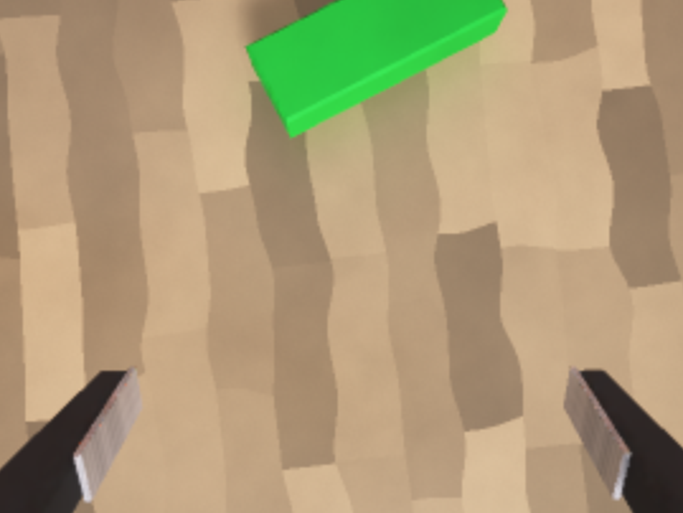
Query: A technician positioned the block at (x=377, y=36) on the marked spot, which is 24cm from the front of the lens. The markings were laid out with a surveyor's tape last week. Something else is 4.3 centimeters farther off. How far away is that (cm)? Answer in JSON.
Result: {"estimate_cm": 28.3}
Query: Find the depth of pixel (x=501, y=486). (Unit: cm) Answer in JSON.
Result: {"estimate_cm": 24.5}
